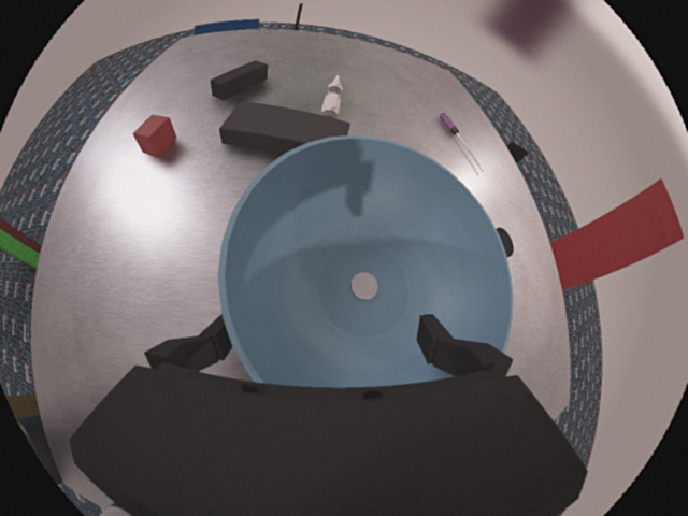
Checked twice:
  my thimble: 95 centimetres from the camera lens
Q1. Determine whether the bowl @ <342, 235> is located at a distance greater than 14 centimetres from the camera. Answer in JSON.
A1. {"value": true}

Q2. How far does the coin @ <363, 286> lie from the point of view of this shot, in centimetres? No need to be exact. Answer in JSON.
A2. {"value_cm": 16}

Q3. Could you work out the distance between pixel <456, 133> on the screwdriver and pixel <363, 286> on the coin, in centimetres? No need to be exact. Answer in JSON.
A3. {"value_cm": 28}

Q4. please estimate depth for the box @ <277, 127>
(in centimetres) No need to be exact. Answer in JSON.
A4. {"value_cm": 17}

